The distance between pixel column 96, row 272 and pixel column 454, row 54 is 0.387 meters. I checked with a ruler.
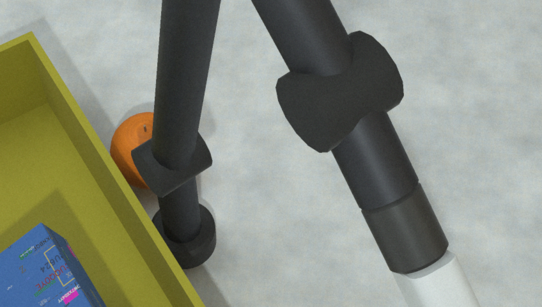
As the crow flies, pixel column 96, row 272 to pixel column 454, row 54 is 0.387 meters.
